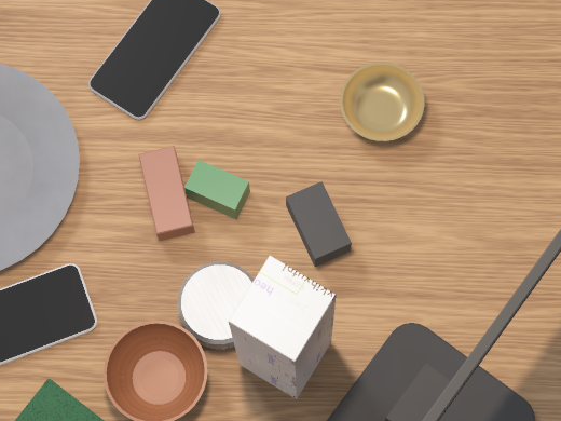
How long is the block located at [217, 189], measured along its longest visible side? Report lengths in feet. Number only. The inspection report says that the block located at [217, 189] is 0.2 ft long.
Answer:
0.2
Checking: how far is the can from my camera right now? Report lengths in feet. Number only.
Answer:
4.3
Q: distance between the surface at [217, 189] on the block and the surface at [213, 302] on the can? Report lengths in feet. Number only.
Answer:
0.4
